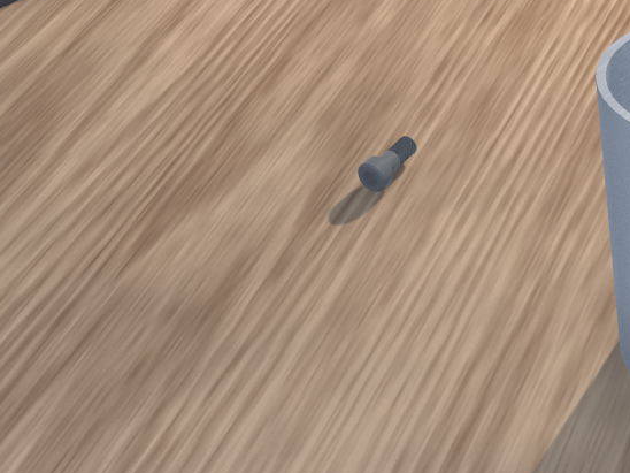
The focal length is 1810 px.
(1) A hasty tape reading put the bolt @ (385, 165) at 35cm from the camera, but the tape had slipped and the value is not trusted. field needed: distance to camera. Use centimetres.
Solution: 67.6cm.
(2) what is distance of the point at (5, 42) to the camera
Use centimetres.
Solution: The depth is 78.6cm.
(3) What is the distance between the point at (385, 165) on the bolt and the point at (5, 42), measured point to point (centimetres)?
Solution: Roughly 20cm.
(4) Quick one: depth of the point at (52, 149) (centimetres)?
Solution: Roughly 71.9cm from the viewpoint.
